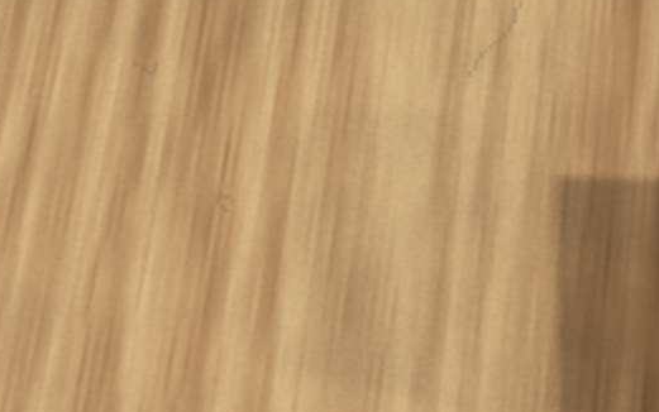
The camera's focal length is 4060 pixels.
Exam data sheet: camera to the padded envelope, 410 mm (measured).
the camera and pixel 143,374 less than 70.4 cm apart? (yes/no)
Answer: yes
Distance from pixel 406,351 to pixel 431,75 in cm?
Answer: 5 cm
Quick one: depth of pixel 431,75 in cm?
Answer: 58.4 cm
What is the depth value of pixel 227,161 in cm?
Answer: 57.3 cm
